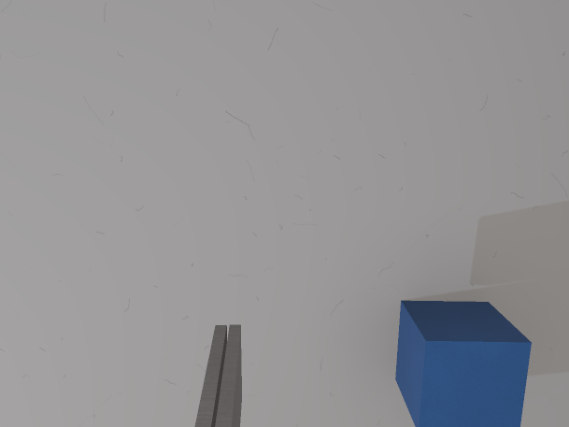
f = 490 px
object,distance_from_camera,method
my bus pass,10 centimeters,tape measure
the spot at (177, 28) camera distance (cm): 17
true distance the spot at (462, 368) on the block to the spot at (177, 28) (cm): 15
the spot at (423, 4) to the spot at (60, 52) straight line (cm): 13
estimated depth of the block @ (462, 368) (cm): 16
